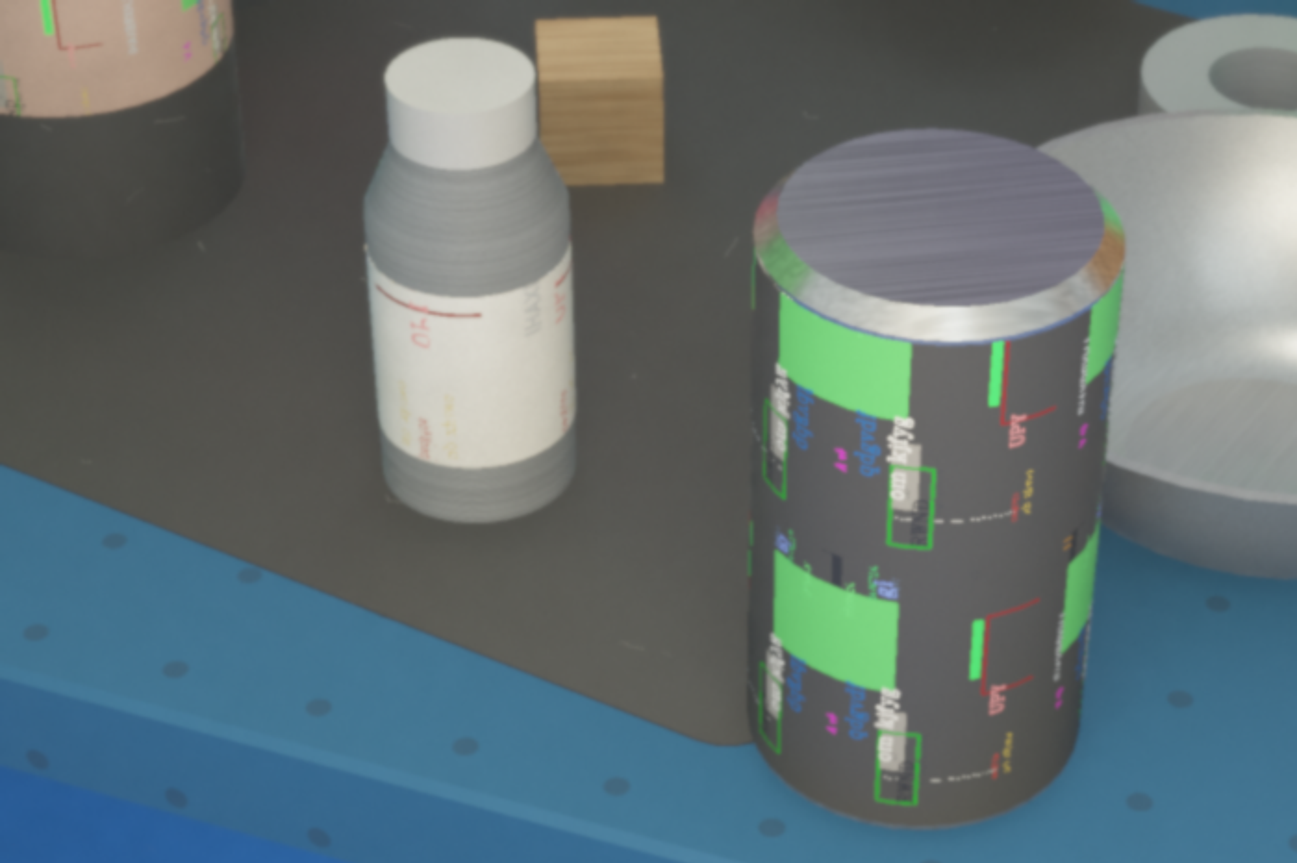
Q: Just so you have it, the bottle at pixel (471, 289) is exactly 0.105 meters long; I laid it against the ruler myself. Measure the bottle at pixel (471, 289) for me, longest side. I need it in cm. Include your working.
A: Actual span ≈ 10.5 cm (as stated)
Answer: 10.5 cm
